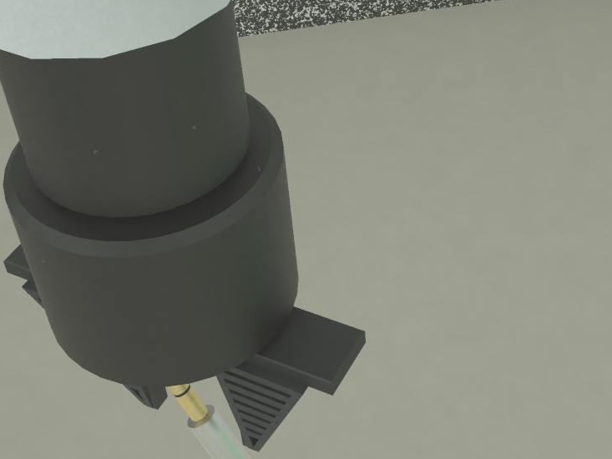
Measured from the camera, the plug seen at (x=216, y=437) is 36.8 centimetres away.
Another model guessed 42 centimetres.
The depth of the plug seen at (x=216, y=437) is 36.8 centimetres.
